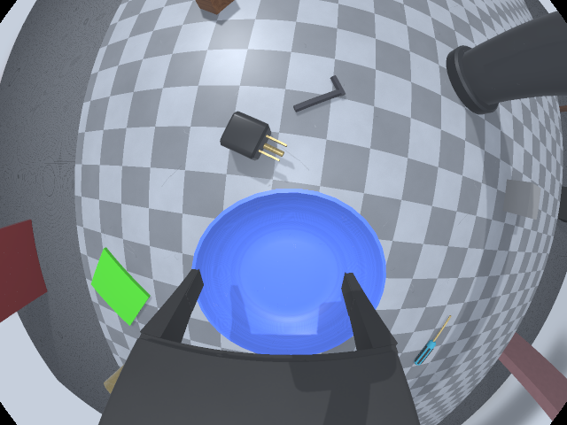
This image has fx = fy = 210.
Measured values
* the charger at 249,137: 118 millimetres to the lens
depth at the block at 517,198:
126 millimetres
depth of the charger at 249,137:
118 millimetres
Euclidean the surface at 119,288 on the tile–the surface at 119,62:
230 millimetres
